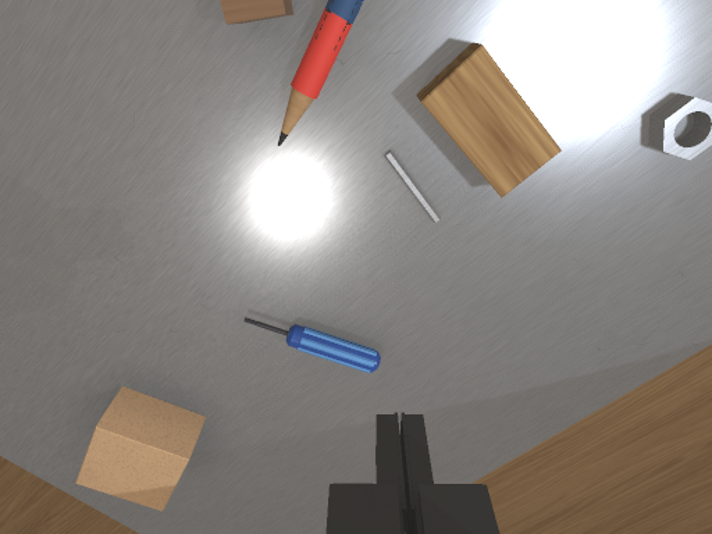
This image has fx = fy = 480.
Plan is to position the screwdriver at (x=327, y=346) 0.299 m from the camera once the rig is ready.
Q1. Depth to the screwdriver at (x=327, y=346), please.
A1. 0.355 m

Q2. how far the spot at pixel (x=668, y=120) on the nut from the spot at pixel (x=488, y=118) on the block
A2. 0.107 m

